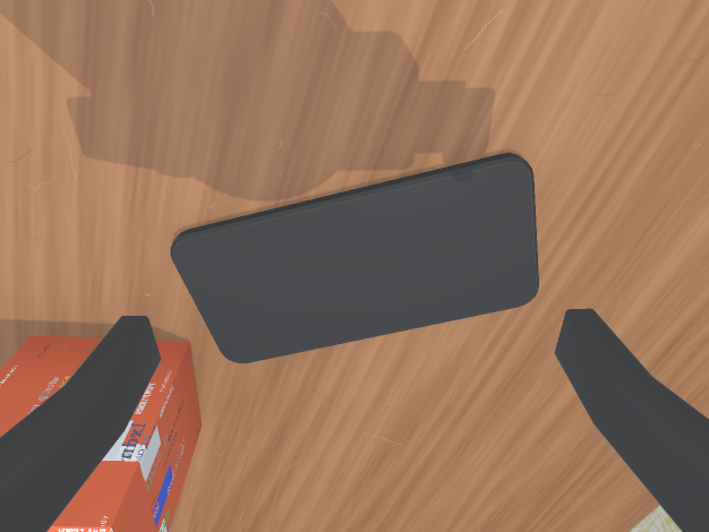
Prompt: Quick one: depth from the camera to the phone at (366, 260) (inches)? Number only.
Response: 7.9

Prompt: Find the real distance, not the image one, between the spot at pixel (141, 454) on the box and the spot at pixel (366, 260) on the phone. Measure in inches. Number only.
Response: 4.6

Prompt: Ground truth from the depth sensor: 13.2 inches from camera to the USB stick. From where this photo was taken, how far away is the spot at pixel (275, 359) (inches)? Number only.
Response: 9.5

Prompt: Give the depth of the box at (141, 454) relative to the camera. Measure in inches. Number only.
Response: 6.9

